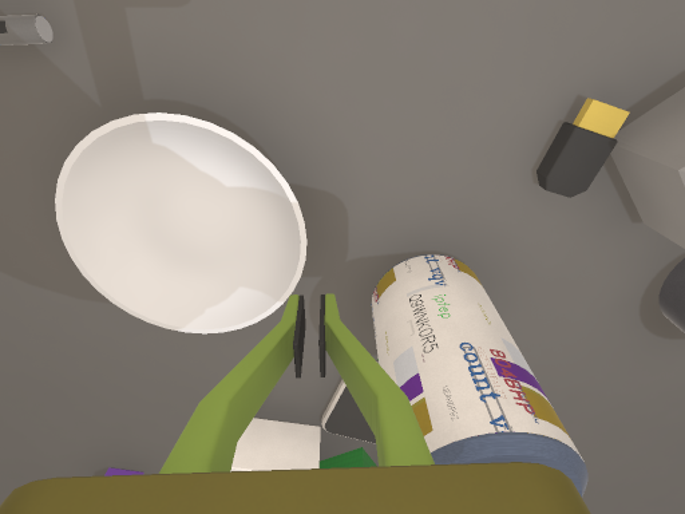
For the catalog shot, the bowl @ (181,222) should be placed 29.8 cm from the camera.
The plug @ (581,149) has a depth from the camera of 18.4 cm.
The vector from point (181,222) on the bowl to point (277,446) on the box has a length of 17.1 cm.
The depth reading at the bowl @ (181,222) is 20.9 cm.
